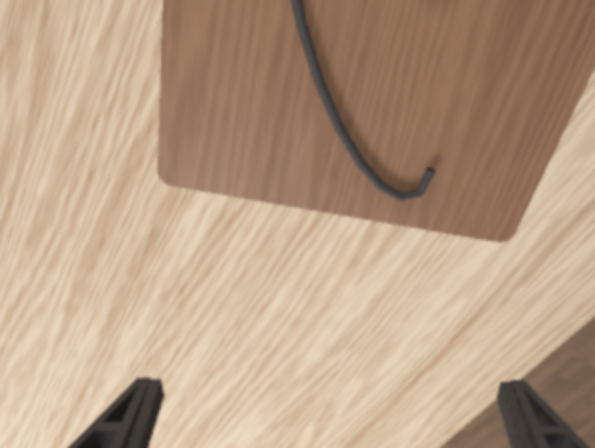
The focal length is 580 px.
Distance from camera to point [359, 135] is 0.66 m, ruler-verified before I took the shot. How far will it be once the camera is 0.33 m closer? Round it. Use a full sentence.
That would be 0.33 m.
